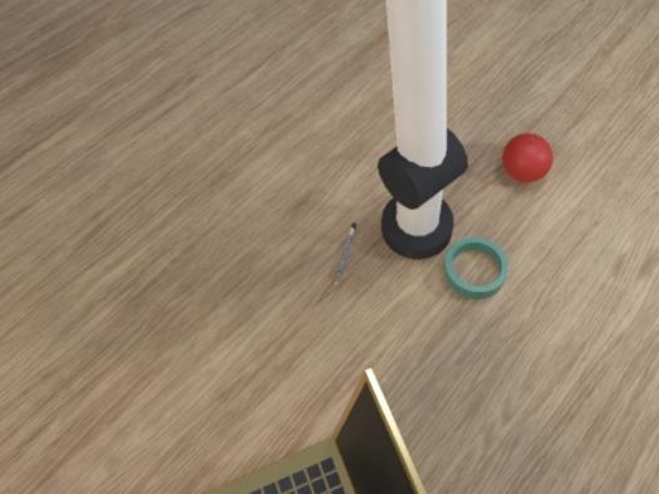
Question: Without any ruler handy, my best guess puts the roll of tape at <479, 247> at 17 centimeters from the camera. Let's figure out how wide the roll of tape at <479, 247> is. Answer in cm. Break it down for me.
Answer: Depth ≈ 99.3 cm
Edge pixels: (445, 268), (508, 268)
Apparent size = 508 − 445 = 63 px
Focal length ≈ 660 px
Actual size = depth × apparent size / focal length = 99.3 × 63 / 660 = 9.5 cm
